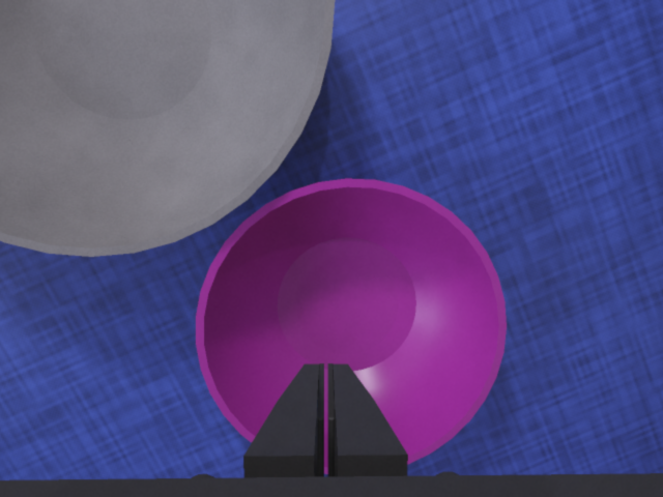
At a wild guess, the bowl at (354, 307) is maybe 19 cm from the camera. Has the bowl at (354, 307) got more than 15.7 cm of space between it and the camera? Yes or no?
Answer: yes
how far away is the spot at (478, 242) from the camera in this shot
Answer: 19.6 cm
